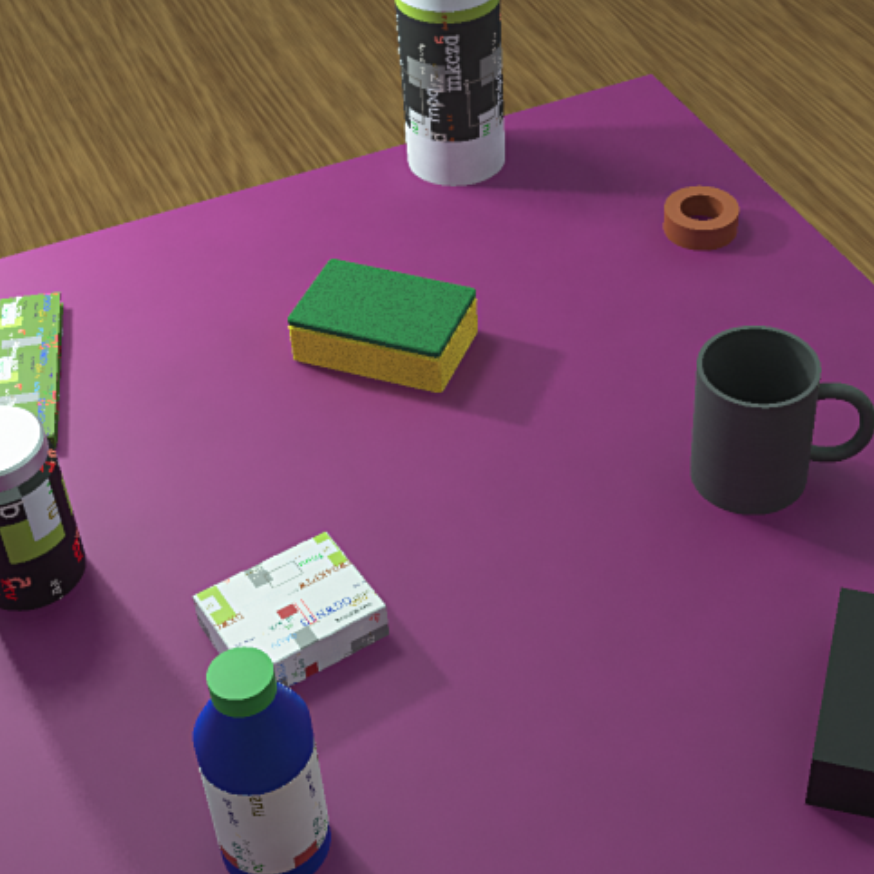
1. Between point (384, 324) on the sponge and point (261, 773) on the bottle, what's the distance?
Close to 39.2 cm.
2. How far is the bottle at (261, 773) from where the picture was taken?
It's 75.3 cm away.
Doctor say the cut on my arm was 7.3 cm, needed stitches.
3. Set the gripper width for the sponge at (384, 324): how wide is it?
Maybe 7.7 cm.
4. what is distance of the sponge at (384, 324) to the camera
Somewhere near 108.3 cm.
